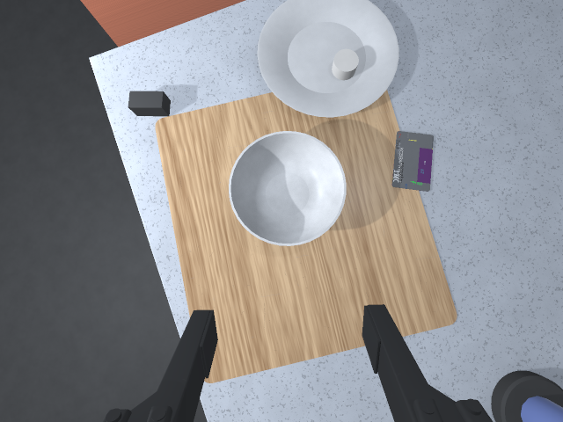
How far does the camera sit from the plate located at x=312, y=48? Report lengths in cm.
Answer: 47.6
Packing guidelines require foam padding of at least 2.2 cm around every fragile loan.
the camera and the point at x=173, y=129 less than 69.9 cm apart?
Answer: yes
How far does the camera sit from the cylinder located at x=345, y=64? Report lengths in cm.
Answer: 44.7
